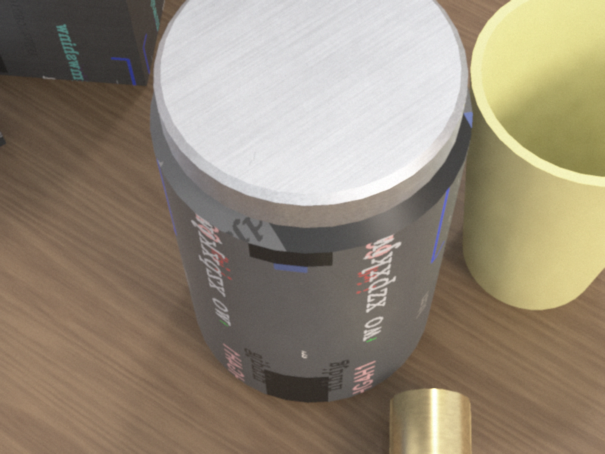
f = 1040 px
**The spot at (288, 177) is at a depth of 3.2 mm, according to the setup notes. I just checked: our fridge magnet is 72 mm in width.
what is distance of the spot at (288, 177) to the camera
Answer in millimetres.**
It looks closer to 246 mm, so I'd double-check that 3.2 mm.

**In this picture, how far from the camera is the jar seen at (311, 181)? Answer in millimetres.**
245 mm

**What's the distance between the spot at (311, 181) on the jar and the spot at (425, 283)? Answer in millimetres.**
82 mm

